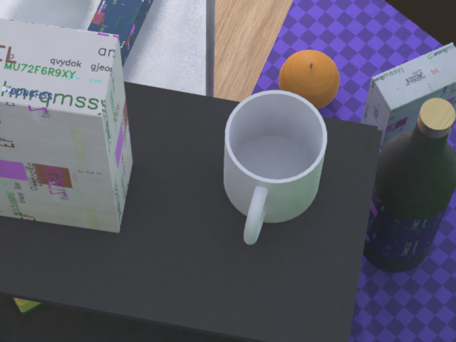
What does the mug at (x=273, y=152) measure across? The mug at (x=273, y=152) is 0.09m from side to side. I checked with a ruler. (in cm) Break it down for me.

Real span ≈ 9.0 cm (given)
Answer: 9.0 cm
